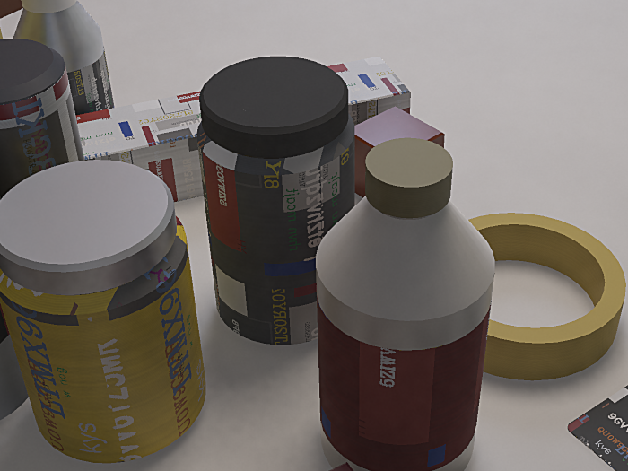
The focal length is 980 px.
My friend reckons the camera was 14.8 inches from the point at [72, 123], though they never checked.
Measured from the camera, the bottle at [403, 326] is 13.4 inches away.
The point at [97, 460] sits 16.2 inches from the camera.
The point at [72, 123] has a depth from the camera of 17.1 inches.
